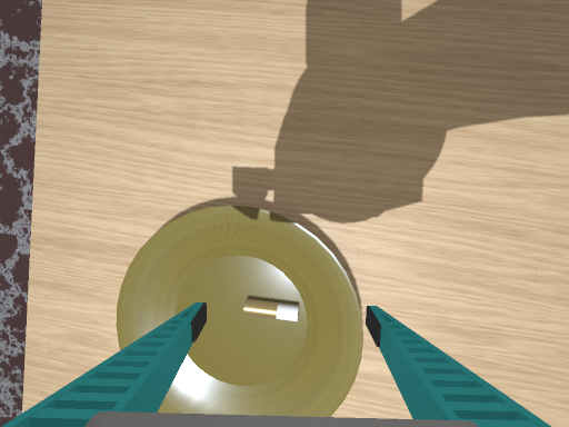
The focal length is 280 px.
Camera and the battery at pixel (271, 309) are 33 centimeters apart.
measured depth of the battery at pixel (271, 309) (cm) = 33
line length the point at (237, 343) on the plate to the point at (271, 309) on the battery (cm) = 7
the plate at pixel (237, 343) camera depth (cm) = 36
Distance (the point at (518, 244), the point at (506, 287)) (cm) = 5
